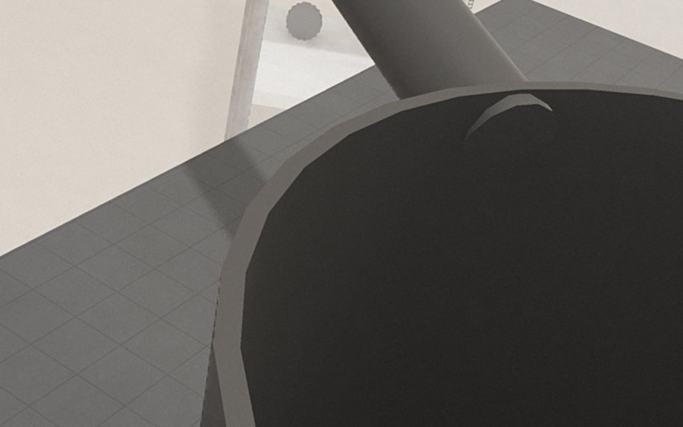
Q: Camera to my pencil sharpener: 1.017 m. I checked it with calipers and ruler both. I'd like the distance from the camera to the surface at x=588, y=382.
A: The distance between the lens and the surface at x=588, y=382 is 0.24 m.
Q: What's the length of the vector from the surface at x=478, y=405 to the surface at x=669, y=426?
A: Measured in 3D, the distance from the surface at x=478, y=405 to the surface at x=669, y=426 is 0.044 m.
